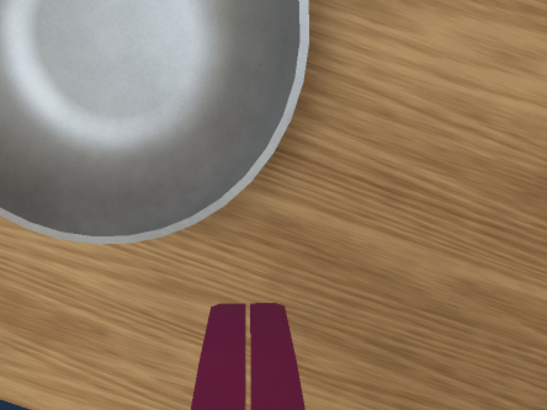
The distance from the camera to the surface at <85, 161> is 0.204 m.
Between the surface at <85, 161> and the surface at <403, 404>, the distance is 0.179 m.
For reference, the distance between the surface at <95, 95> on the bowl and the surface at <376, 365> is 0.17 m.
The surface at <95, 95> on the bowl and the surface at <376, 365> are 0.17 m apart.
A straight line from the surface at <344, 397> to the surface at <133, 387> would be 0.101 m long.
